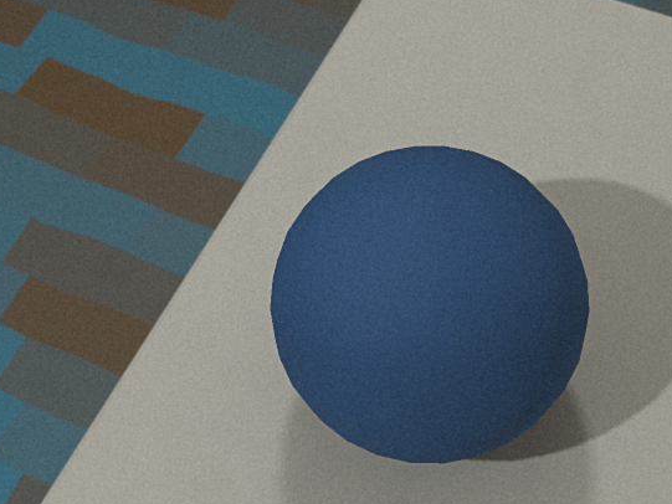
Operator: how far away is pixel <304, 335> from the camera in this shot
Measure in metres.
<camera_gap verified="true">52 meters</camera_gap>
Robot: I think there's been a mix-up: it looks like 0.267 meters, not 52 meters.
